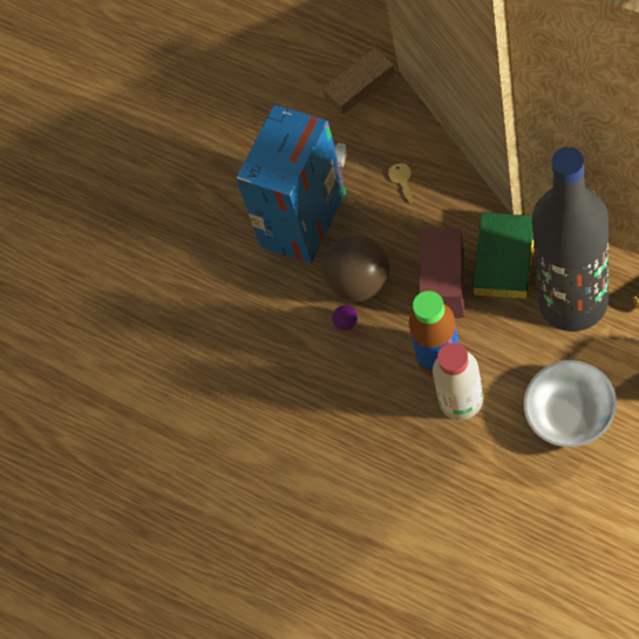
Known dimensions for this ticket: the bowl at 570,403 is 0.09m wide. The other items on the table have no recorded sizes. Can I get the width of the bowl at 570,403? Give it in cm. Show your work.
Physical size ≈ 9.0 cm (as stated)
No estimate is needed, so the answer is 9.0 cm.
